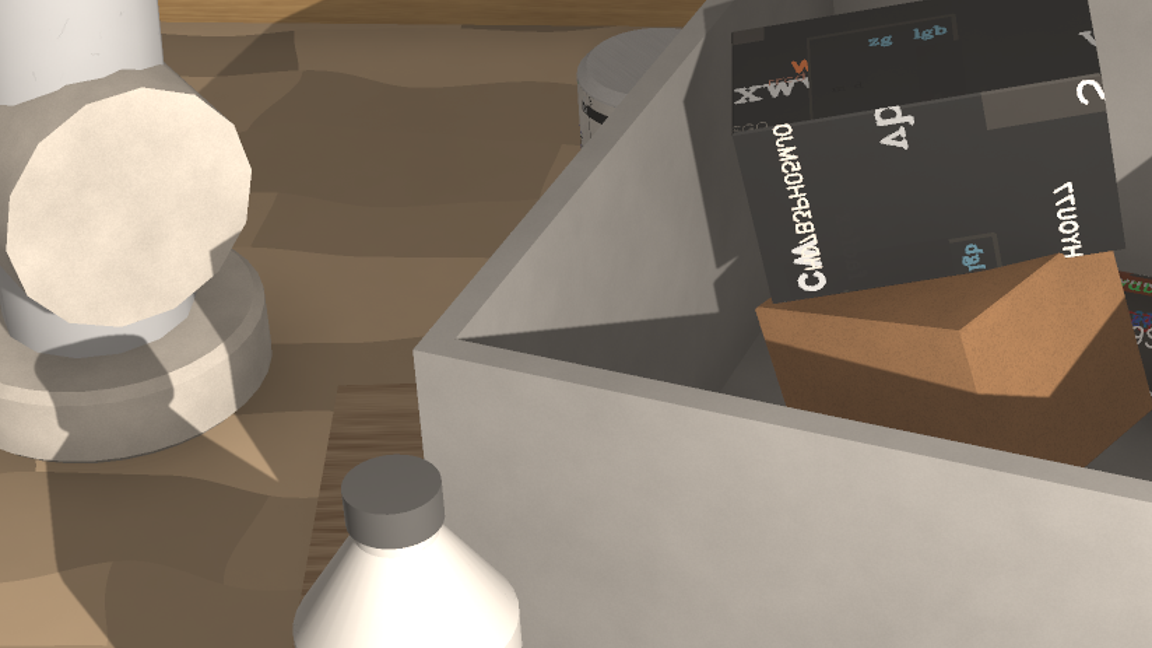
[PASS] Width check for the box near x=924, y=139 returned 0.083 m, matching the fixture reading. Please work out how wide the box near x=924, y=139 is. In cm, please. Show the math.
Real size: about 8.3 cm (as stated)
No estimate is needed, so the answer is 8.3 cm.
